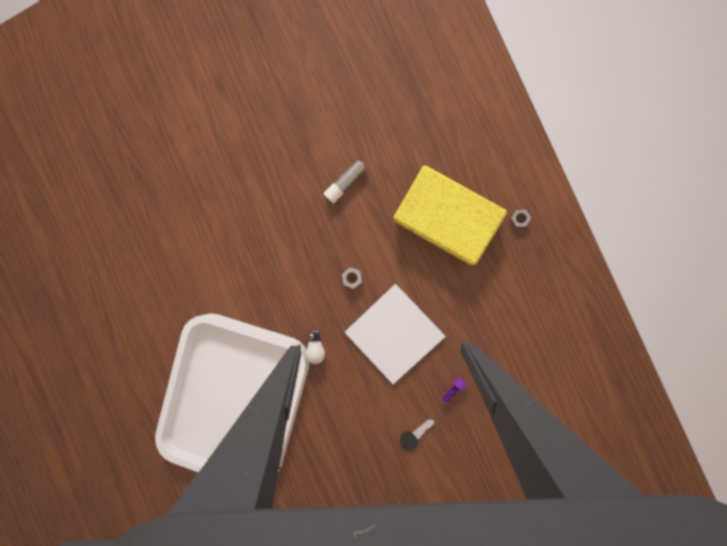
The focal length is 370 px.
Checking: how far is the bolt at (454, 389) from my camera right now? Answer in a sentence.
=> The distance between the lens and the bolt at (454, 389) is 383 millimetres.
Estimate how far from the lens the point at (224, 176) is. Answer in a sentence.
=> The camera depth at the point at (224, 176) is 416 millimetres.
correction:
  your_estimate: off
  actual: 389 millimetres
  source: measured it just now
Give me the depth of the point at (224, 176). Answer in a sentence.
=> The point at (224, 176) sits 389 millimetres from the camera.
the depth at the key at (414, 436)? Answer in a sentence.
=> The distance between the lens and the key at (414, 436) is 369 millimetres.
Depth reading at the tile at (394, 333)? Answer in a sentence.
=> The distance from the camera to the tile at (394, 333) is 367 millimetres.
